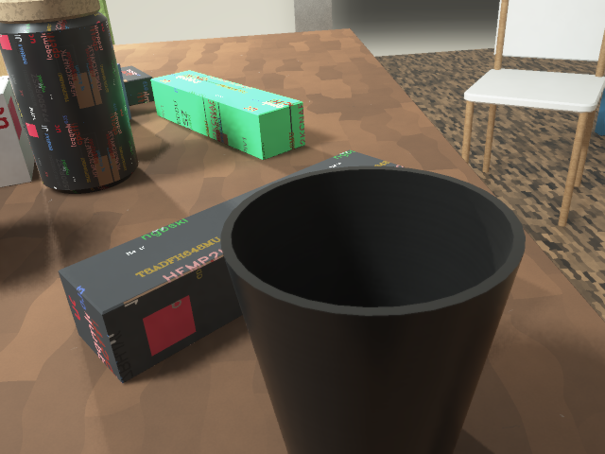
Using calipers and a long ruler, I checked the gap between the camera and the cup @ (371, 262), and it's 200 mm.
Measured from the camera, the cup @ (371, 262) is 200 mm away.
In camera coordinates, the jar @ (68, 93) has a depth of 360 mm.
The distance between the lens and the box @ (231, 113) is 447 mm.
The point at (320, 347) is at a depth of 128 mm.
